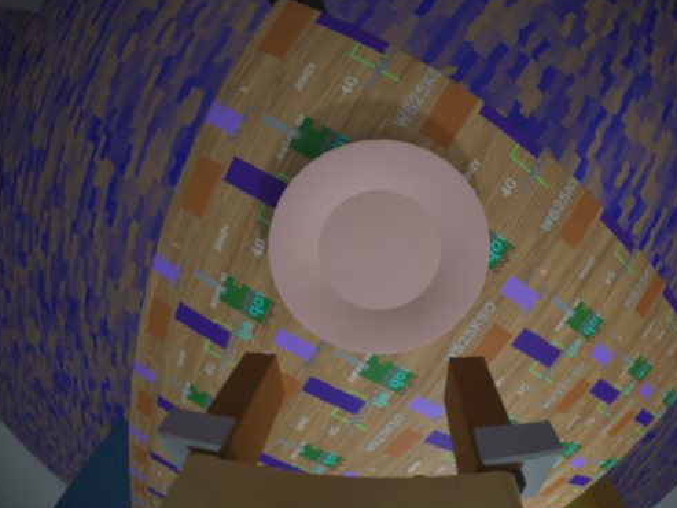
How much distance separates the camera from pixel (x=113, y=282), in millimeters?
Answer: 1233
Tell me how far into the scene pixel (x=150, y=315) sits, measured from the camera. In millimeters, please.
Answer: 334
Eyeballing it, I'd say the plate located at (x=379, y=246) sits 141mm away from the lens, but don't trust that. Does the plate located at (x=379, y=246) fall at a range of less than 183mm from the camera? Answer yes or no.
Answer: No.
